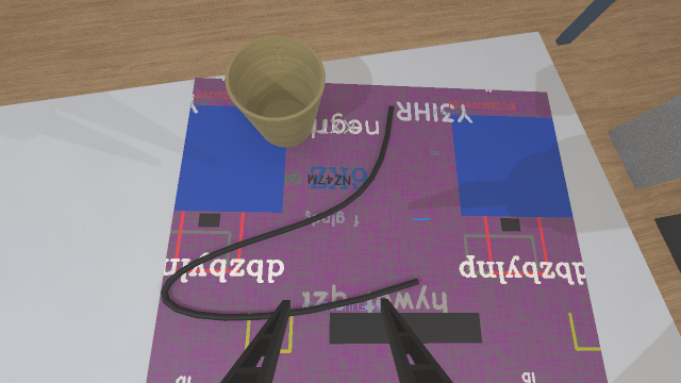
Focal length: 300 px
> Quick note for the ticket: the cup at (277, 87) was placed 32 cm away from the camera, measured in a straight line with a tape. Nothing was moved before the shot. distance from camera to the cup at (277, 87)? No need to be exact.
From what you told me, 32 cm.
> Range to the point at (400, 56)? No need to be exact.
The depth is 37 cm.
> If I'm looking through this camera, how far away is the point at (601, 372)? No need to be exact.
It's 28 cm away.
